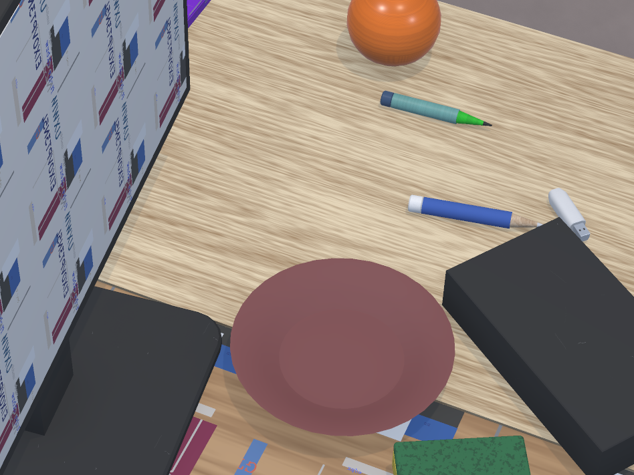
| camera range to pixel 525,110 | 155 cm. |
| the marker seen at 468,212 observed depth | 146 cm. |
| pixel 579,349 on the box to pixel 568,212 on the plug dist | 16 cm. |
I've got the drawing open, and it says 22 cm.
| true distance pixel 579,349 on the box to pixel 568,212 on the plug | 22 cm. |
